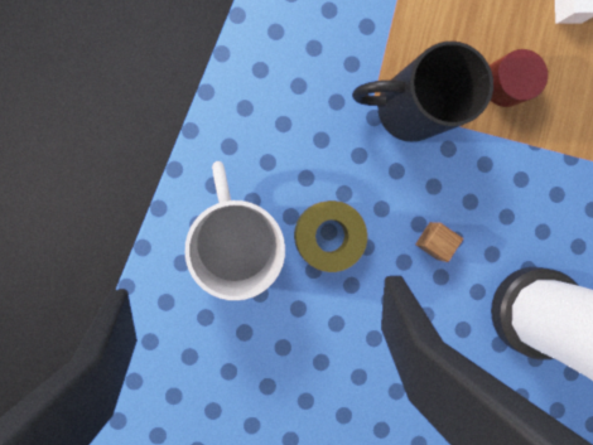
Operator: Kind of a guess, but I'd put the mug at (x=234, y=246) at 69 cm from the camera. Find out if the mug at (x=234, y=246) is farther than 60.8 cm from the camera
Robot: No
